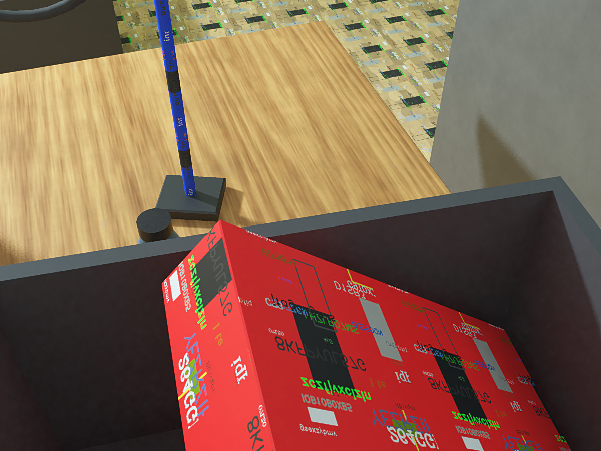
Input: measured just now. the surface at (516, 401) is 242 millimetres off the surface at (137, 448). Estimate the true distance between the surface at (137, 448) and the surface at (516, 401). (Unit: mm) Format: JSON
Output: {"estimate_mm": 242}
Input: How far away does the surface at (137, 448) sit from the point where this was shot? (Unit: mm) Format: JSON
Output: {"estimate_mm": 433}
